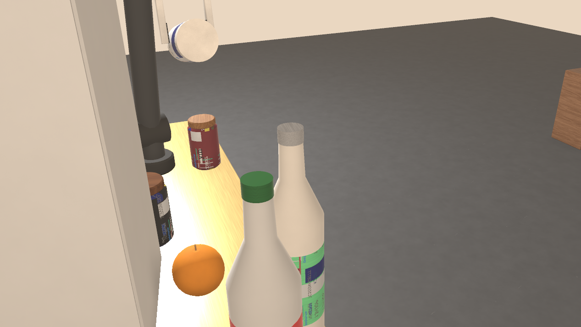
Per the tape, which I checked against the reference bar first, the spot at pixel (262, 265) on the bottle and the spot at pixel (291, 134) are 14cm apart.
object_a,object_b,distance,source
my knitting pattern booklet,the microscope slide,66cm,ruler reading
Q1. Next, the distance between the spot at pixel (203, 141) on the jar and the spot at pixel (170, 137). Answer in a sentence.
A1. A string stretched from the spot at pixel (203, 141) on the jar to the spot at pixel (170, 137) would measure 7.3cm.

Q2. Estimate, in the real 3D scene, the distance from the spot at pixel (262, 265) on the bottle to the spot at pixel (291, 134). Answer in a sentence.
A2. The distance from the spot at pixel (262, 265) on the bottle to the spot at pixel (291, 134) is 14cm.

